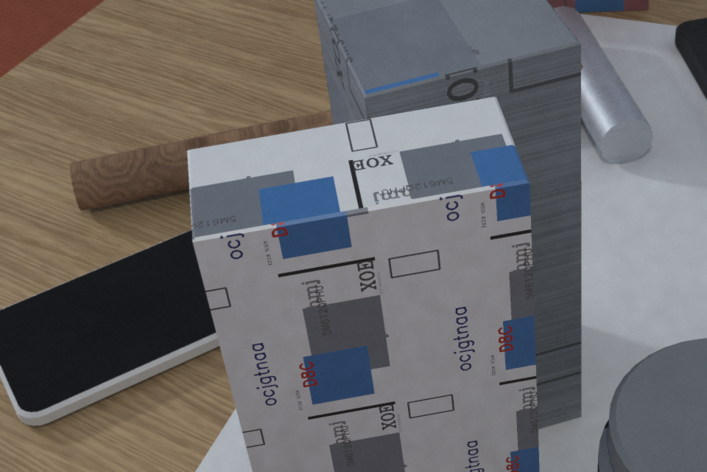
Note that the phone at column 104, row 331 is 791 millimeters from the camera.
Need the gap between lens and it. 791 millimeters
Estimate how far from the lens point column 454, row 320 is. around 501 millimeters
